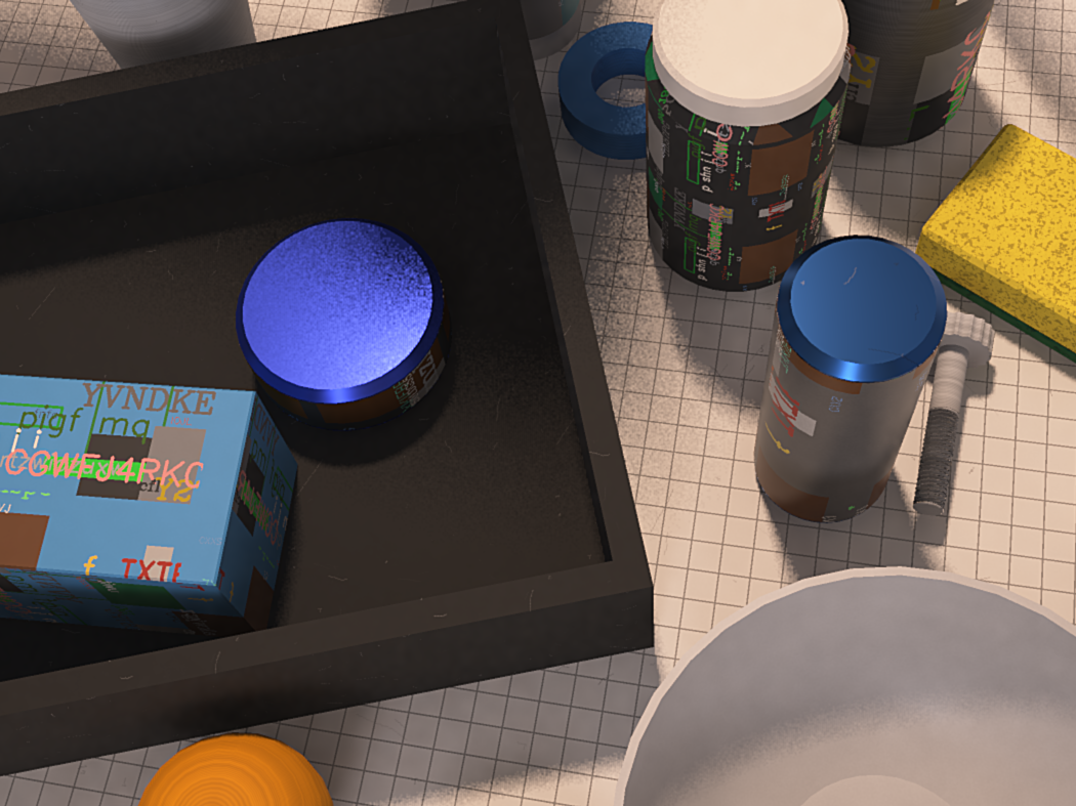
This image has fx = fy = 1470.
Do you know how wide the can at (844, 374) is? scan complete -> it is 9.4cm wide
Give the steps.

Physical span: about 9.4 cm (your figure)
No estimate is needed, so the answer is 9.4 cm.
